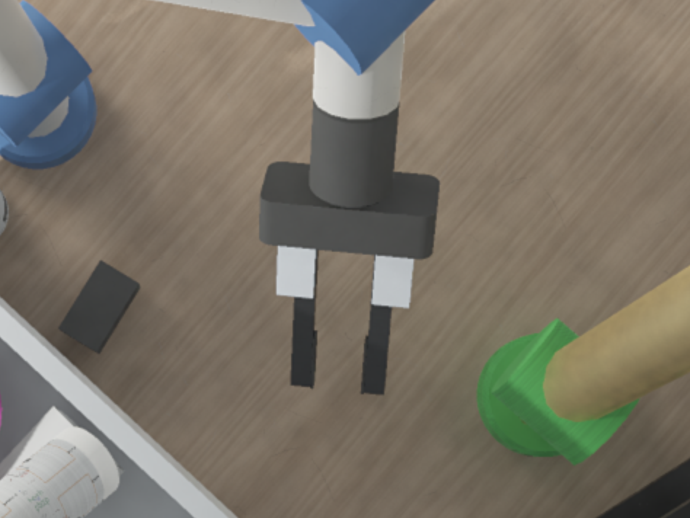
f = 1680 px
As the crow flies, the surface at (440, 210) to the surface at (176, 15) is 24.7 cm.
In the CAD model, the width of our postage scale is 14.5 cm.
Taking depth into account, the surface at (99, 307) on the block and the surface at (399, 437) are 24.2 cm apart.
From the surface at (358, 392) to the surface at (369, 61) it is 35.9 cm.
